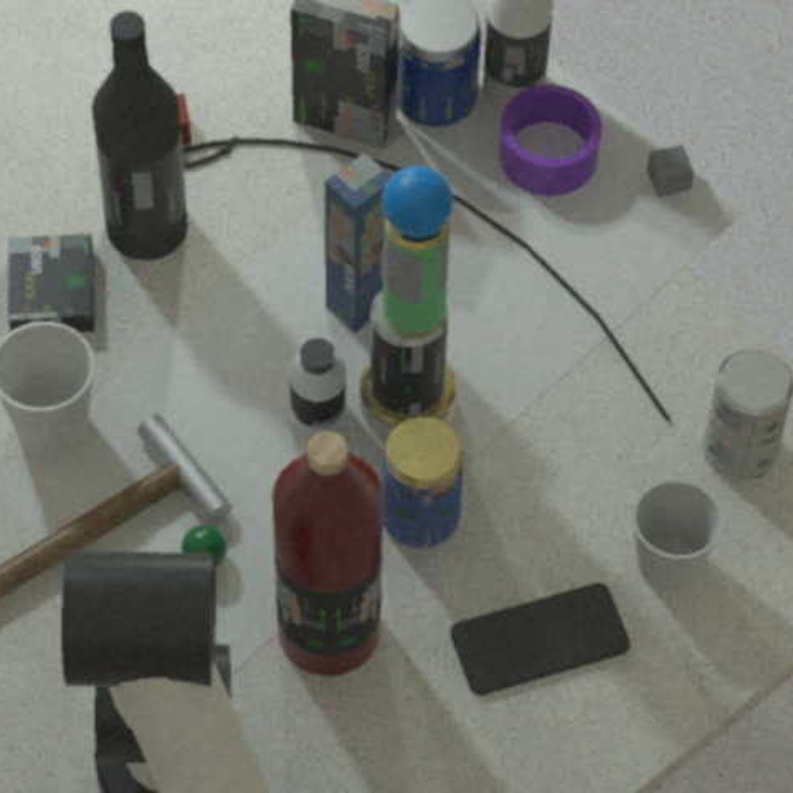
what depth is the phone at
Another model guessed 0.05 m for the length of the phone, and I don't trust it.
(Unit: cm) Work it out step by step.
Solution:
Actual span ~ 14.3 cm
Edge pixels: (459, 661), (618, 615)
Span in the image = sqrt((618 - 459)**2 + (661 - 615)**2) = 166 px
Focal length ~ 3040 px
Distance = focal length * actual span / span in the image = 3040 * 14.3 / 166 = 261.9 cm
